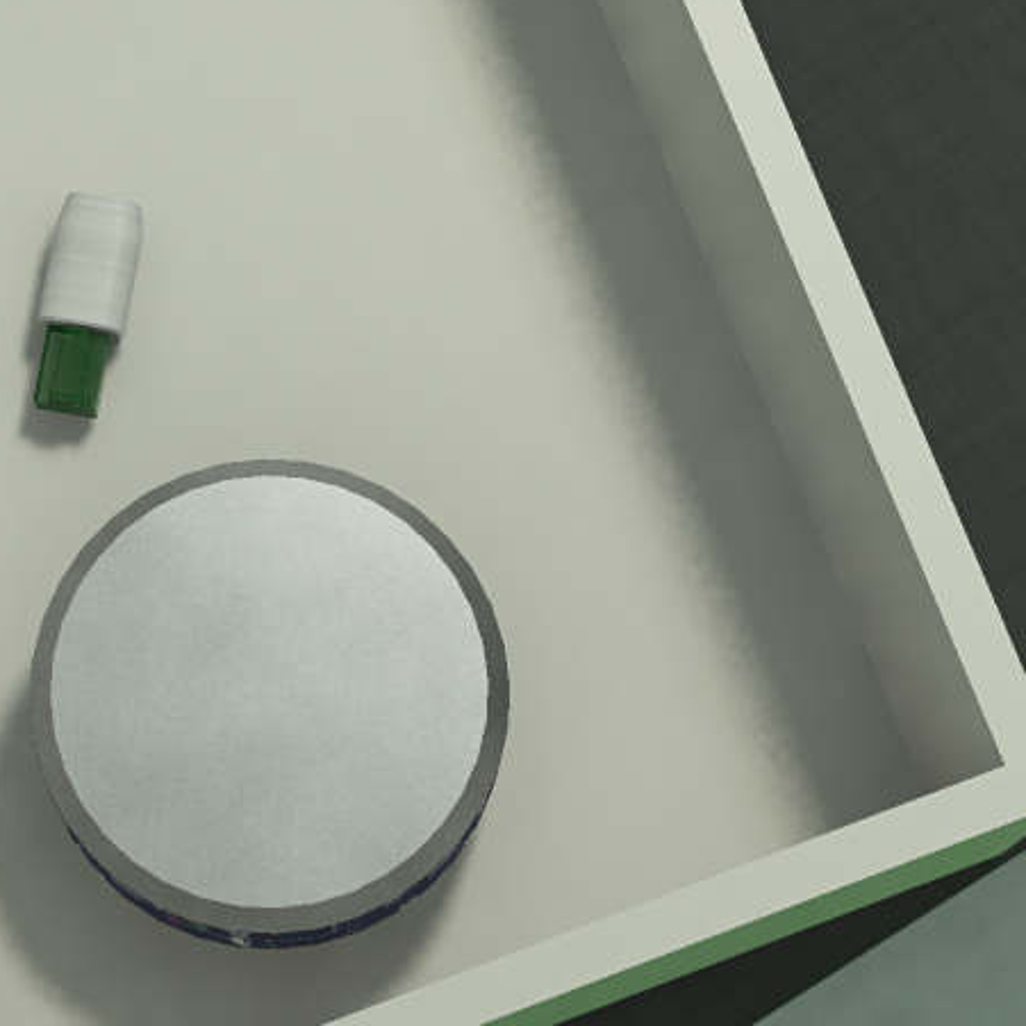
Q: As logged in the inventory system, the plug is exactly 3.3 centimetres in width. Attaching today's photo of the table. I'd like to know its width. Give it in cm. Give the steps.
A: Physical span ~ 3.3 cm (given)
There's nothing to calculate: the width is 3.3 cm.
